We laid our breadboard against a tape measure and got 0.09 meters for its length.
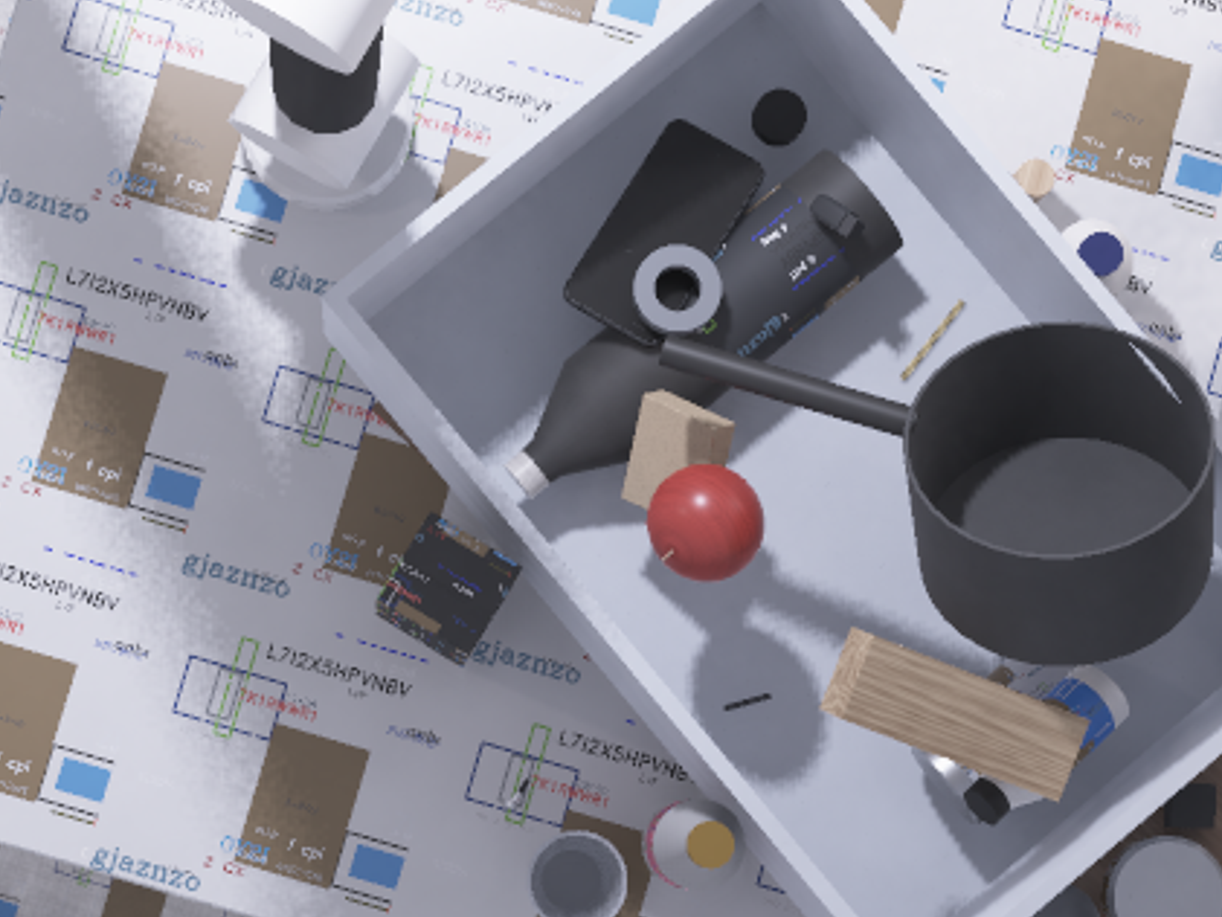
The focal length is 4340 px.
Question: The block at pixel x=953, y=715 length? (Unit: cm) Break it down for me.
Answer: Distance ≈ 281.3 cm
Opposite edges: (837, 669), (1073, 760)
Size in the image = sqrt((1073 - 837)^2 + (760 - 669)^2) = 253 px
Actual size = distance * size in the image / focal length = 281.3 * 253 / 4340 = 16.4 cm
